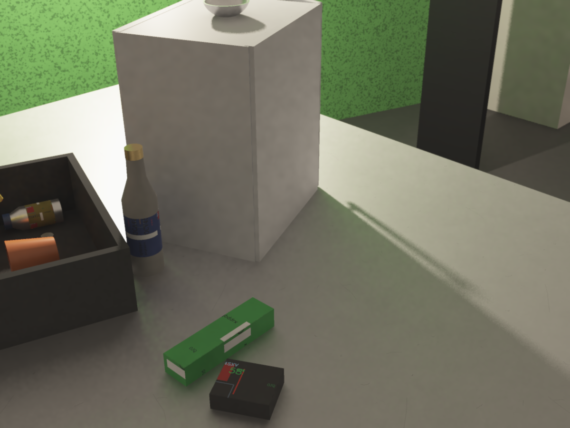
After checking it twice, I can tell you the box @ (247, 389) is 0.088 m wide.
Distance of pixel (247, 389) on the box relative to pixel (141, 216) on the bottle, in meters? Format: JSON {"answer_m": 0.374}
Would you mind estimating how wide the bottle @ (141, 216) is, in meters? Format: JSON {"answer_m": 0.059}
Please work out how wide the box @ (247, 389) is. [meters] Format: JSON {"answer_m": 0.088}
